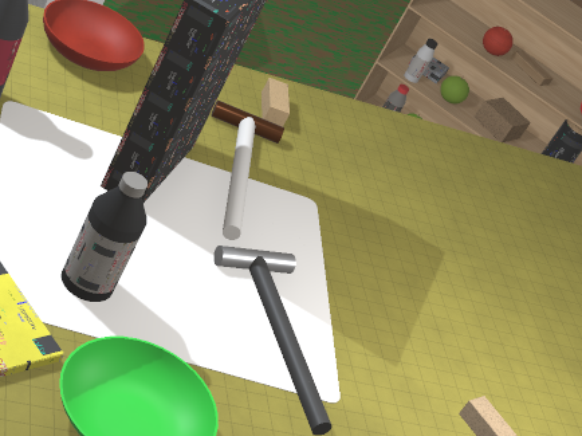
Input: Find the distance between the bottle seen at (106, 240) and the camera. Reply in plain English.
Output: Maybe 4.7 feet.
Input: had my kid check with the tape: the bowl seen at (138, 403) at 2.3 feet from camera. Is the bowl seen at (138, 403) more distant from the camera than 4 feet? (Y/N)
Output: N.
